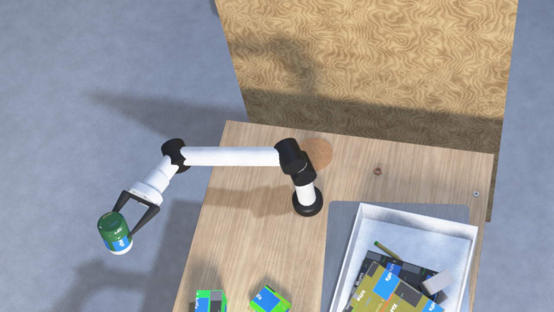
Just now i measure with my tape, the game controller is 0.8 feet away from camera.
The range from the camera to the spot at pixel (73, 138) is 12.4 feet.
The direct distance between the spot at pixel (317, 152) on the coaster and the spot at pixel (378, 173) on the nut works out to 0.6 feet.
